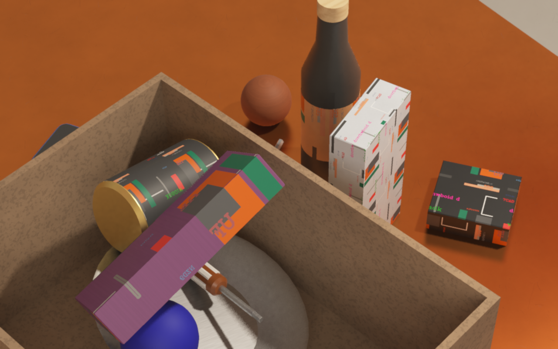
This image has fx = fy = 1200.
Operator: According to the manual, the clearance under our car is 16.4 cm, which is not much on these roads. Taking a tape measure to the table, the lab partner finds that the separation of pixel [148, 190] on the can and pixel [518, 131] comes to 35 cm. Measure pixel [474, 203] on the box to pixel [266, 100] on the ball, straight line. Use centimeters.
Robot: 18.6
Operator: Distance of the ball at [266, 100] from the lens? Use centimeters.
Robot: 96.3
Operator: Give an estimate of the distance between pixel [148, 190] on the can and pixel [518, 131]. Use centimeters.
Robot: 35
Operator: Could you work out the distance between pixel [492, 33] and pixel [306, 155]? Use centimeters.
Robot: 24.4
